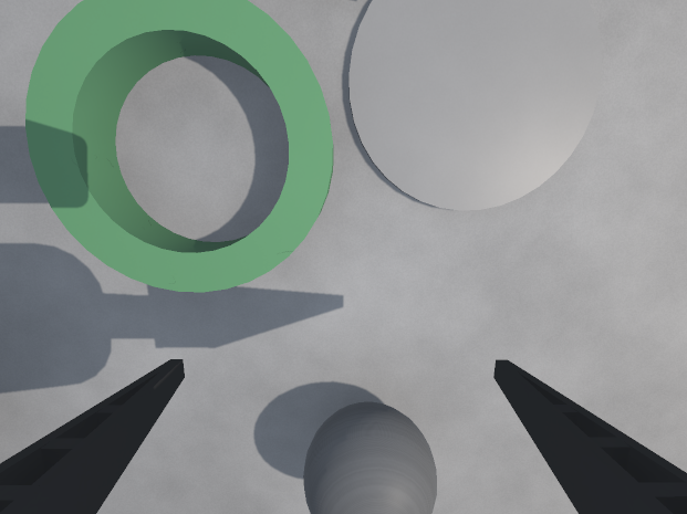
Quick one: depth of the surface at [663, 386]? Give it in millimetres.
174 millimeters.
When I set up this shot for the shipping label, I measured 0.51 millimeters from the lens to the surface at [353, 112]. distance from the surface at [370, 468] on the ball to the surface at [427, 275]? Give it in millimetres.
82 millimeters.
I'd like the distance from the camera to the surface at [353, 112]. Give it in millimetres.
I think there's been a mix-up: it looks like 140 millimeters, not 0.51 millimeters.
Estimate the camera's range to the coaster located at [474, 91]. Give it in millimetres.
139 millimeters.
